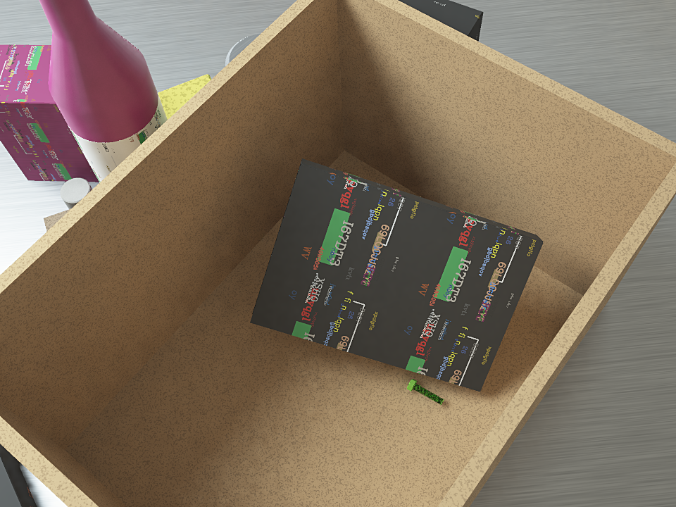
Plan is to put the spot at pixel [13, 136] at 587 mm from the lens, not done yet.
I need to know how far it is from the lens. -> I'd say 708 mm.
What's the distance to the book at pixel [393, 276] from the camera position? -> The book at pixel [393, 276] sits about 603 mm away.
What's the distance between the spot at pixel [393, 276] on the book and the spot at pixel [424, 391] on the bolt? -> Roughly 109 mm.
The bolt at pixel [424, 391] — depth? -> 643 mm, roughly.
